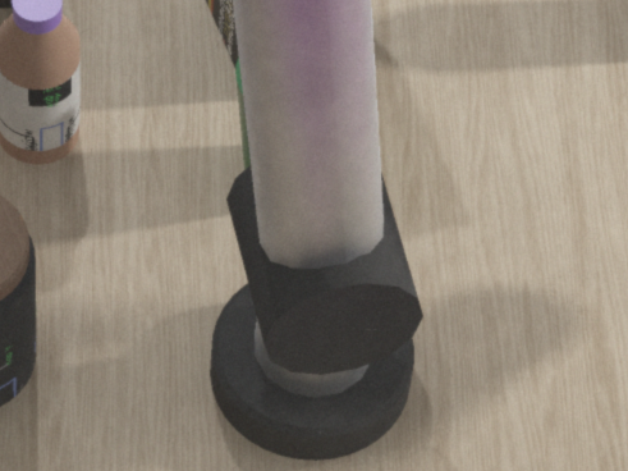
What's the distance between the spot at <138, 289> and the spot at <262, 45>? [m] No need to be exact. 0.4
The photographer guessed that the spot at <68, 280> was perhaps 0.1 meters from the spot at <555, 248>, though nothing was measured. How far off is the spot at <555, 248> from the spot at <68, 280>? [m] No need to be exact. 0.3
